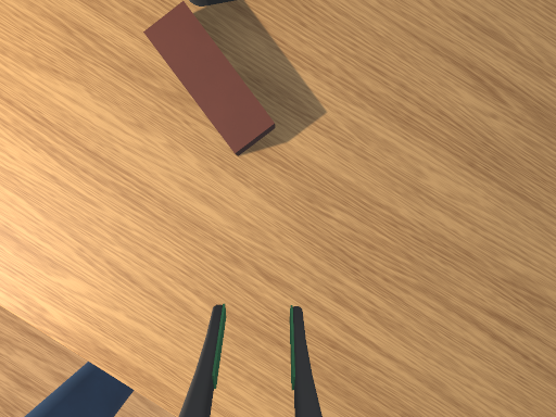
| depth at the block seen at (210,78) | 28.8 cm |
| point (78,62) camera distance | 31.1 cm |
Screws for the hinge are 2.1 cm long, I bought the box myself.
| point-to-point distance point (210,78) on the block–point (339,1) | 12 cm |
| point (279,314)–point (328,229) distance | 7.9 cm |
